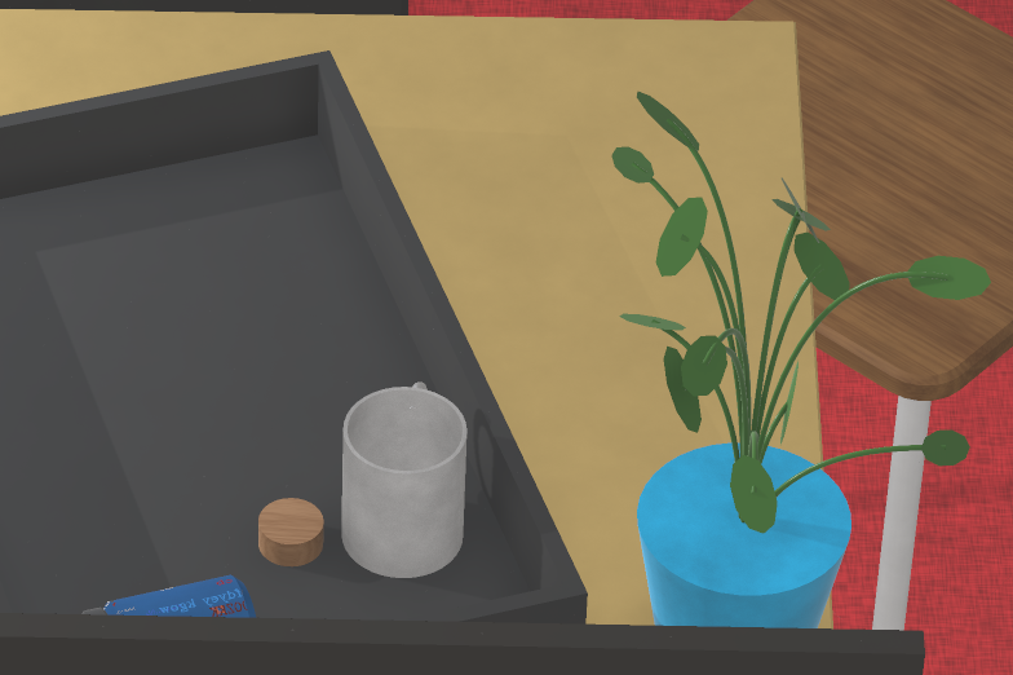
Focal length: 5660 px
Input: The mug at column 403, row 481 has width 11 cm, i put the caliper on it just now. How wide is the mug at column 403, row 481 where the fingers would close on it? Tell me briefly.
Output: 11 cm wide.
